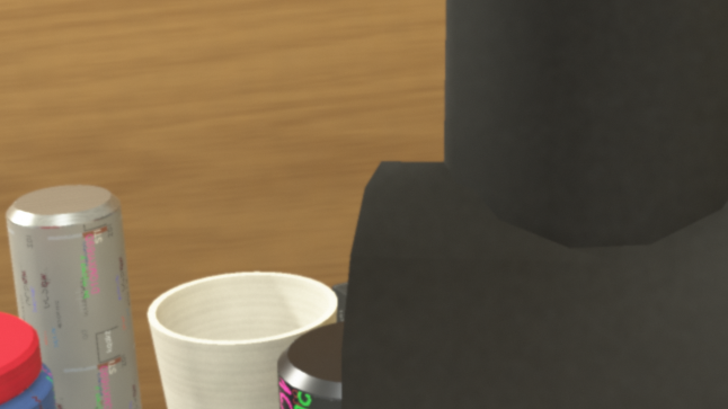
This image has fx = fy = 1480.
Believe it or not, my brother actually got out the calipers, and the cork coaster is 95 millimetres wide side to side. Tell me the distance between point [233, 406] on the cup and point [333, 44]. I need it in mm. Around 493 millimetres, point to point.
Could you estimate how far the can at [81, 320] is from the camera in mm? I'd estimate 675 millimetres.
